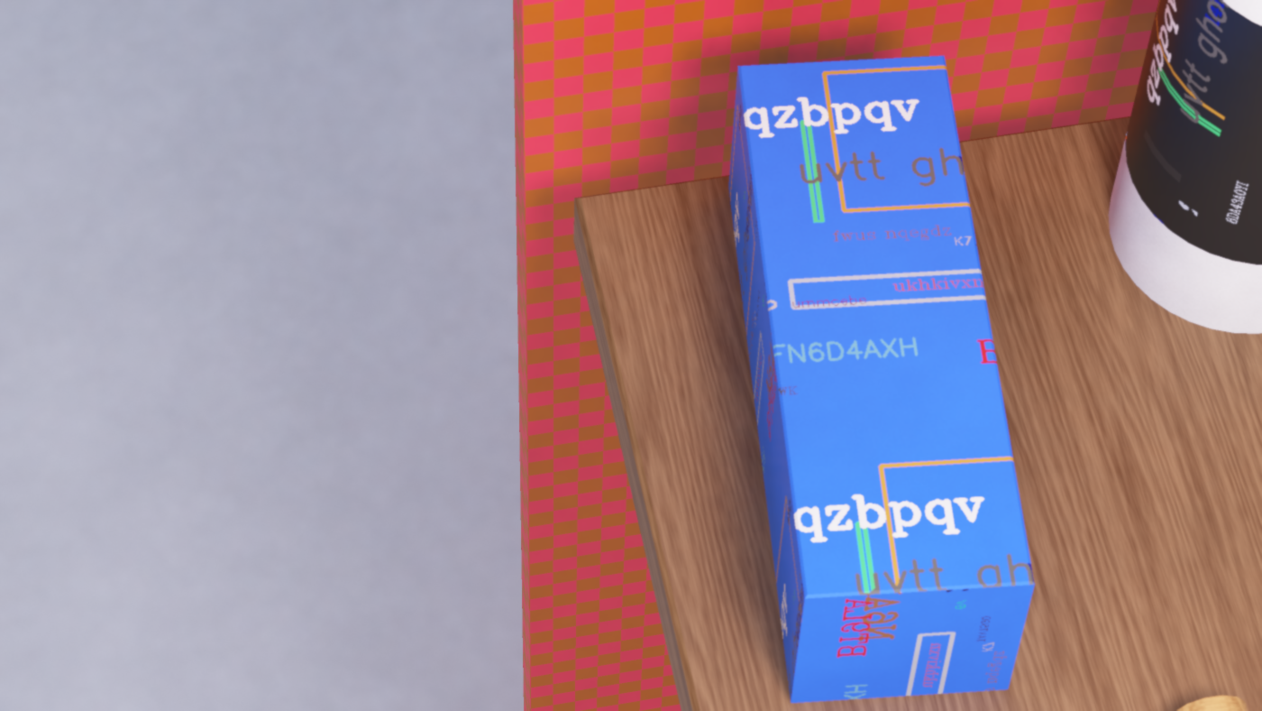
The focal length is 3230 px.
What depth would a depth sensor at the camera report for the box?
Close to 0.999 m.
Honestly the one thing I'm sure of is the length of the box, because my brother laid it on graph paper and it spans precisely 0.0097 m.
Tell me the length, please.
About 0.212 m, going by the photo. Is 0.0097 m a typo?
